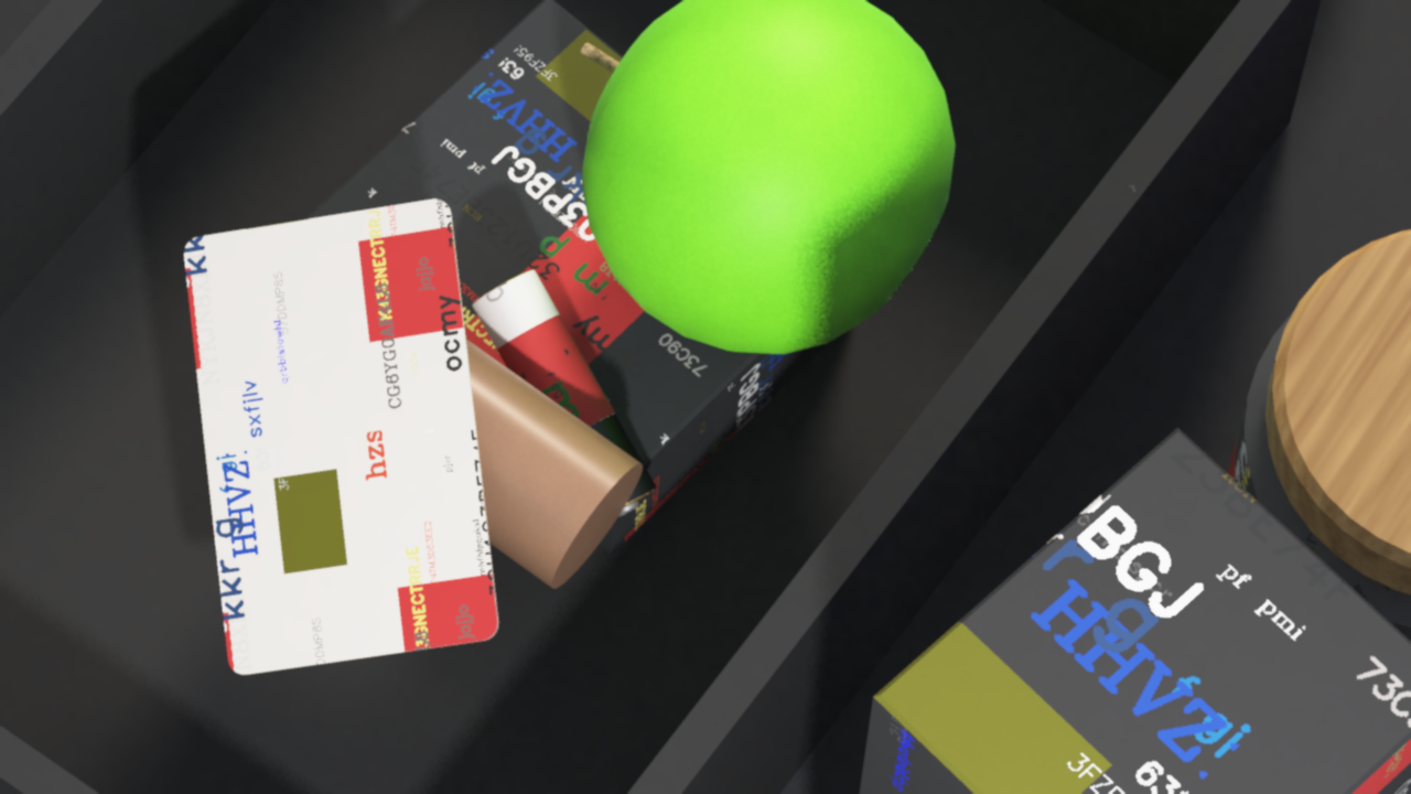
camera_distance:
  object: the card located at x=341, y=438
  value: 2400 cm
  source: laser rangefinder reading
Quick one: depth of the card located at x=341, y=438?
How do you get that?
2400 cm can't be right, so I'll go by the picture.
Real span ≈ 8.6 cm
Edges: (314, 218), (365, 656)
Span in pixels = √((365 − 314)² + (656 − 218)²) = 441 px
Focal length ≈ 5560 px
Depth = focal length × real span ÷ span in pixels = 5560 × 8.6 ÷ 441 = 108.4 cm
